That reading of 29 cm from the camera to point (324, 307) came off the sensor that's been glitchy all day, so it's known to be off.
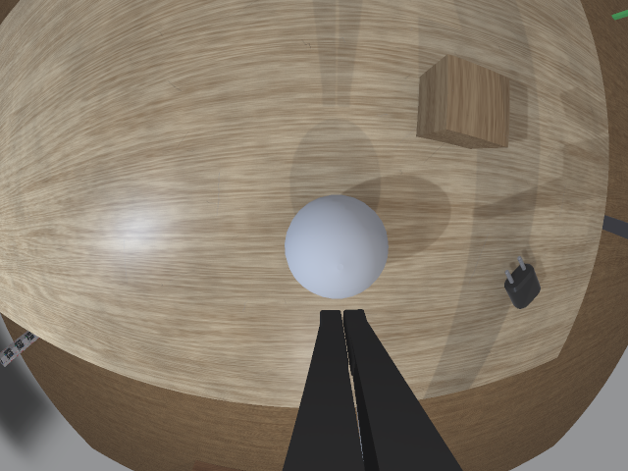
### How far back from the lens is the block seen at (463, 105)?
11.9 cm

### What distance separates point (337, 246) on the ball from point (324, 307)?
10.1 cm

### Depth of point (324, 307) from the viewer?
21.4 cm

